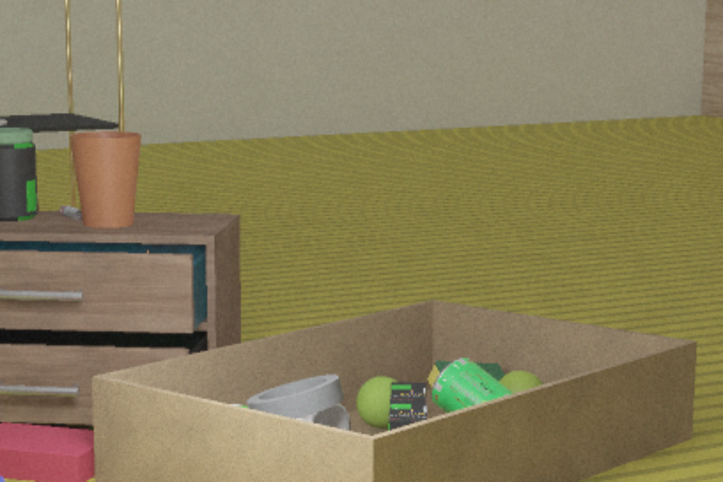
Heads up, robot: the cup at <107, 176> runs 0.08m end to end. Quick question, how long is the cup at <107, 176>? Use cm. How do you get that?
Actual size ≈ 8.0 cm (from the question)
So the length is 8.0 cm.
